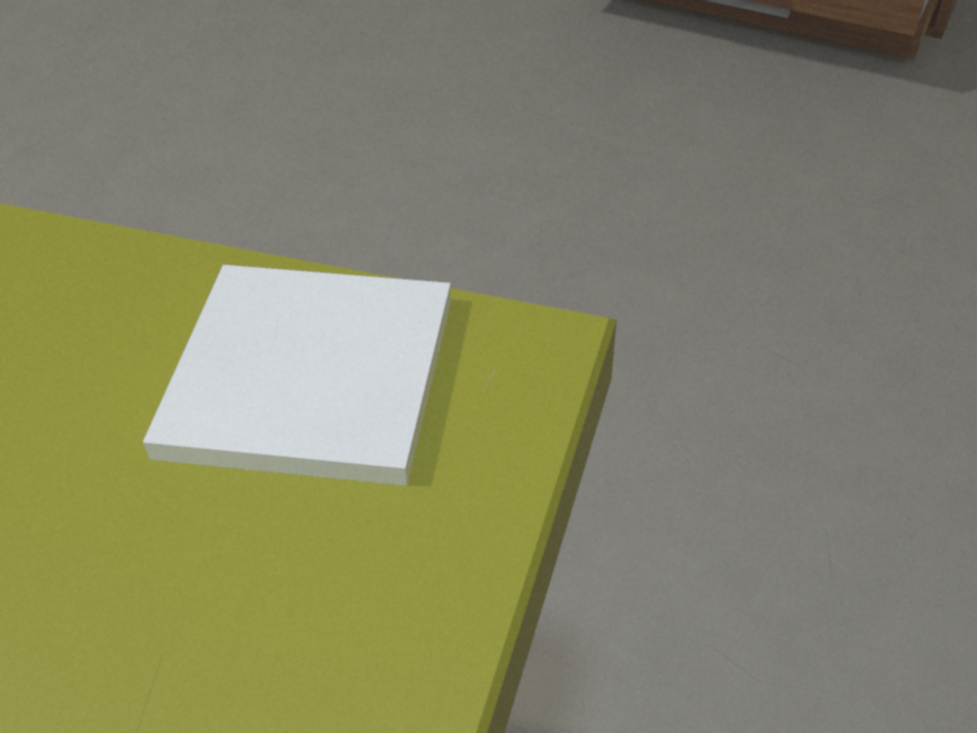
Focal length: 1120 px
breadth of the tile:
2.8 inches.
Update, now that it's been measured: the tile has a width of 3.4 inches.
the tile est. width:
3.4 inches.
